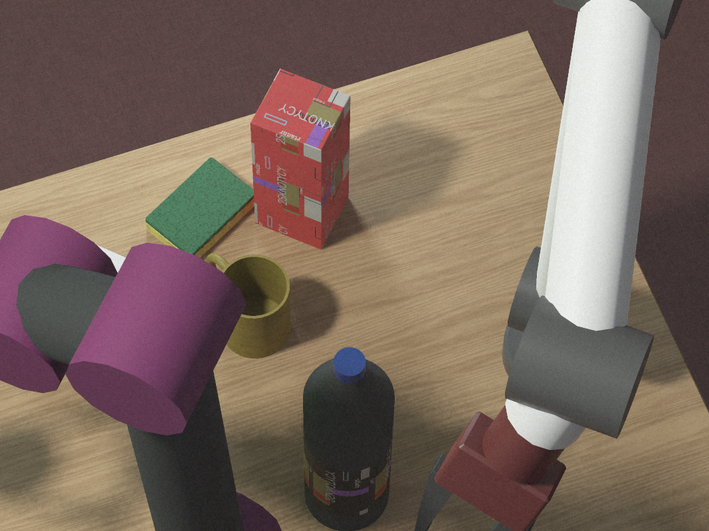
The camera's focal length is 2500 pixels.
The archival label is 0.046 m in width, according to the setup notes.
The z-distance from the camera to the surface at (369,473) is 2.5 m.
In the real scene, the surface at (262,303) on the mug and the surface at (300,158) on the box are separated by 0.2 m, point to point.
